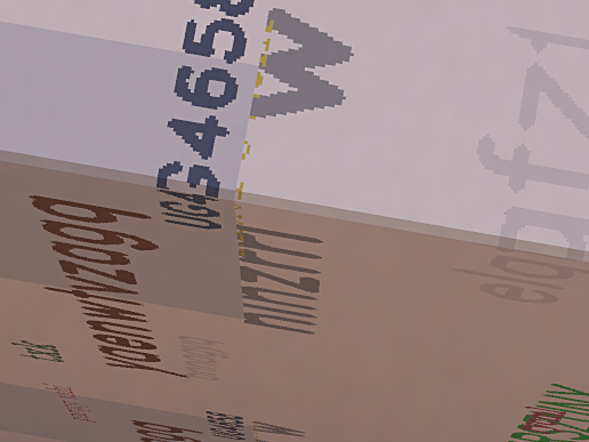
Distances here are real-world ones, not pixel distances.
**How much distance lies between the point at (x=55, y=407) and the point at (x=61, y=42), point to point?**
16.9cm

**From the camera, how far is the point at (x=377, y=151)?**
20.7cm

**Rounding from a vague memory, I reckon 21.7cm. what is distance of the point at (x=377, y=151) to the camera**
20.7cm

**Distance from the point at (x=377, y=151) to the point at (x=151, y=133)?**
2.1cm

